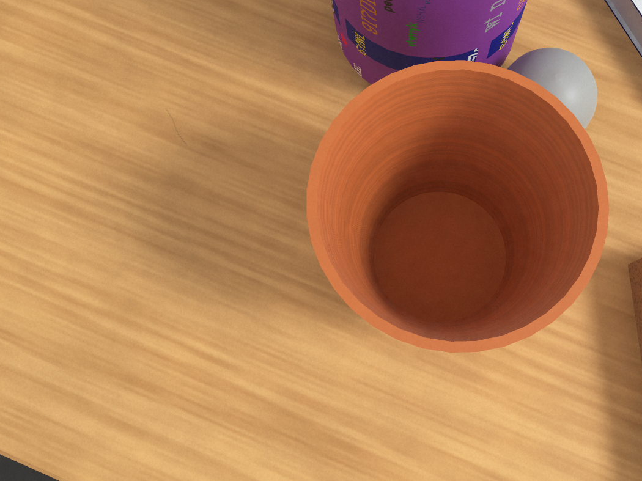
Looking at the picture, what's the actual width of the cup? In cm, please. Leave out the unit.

8.6

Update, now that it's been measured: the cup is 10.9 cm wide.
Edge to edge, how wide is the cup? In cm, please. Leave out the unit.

10.9

